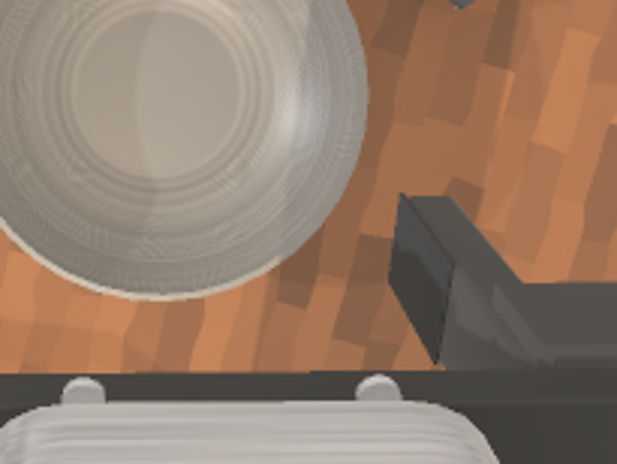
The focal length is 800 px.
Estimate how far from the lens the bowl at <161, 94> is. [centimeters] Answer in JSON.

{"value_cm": 36.5}

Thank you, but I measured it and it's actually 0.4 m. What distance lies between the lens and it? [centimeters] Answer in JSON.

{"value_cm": 40}

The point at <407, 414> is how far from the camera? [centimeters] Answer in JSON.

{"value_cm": 10.2}

